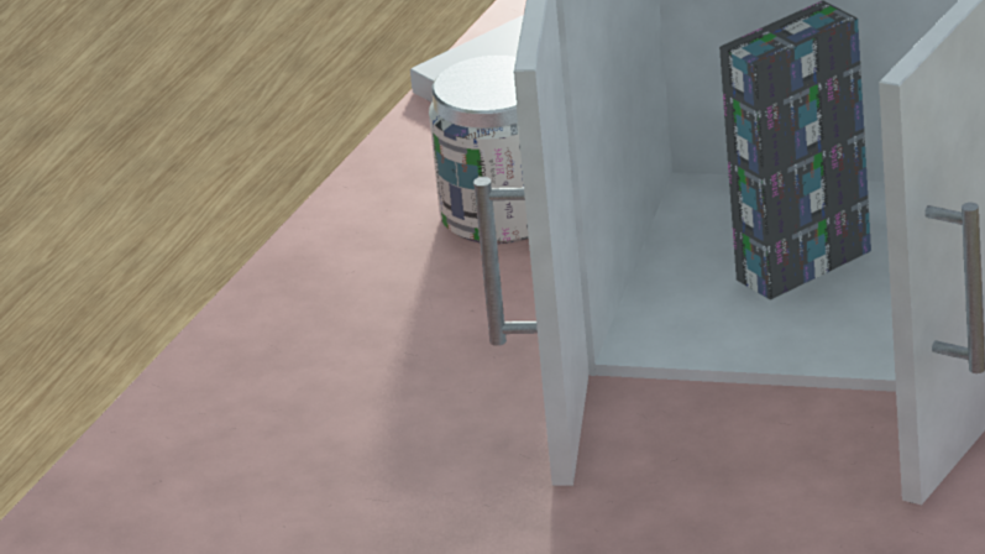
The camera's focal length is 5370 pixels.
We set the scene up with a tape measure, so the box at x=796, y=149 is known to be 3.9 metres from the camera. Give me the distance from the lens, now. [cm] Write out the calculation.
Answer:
Depth = 390.0 cm (your figure)
Answer: 390.0 cm
